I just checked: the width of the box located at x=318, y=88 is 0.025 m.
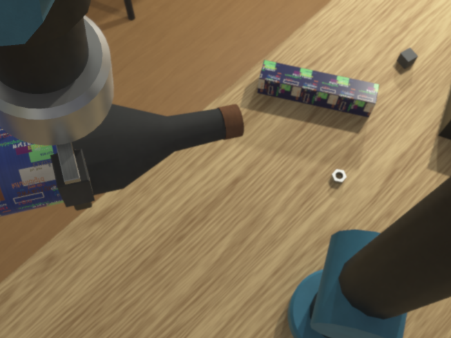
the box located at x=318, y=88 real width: 0.025 m
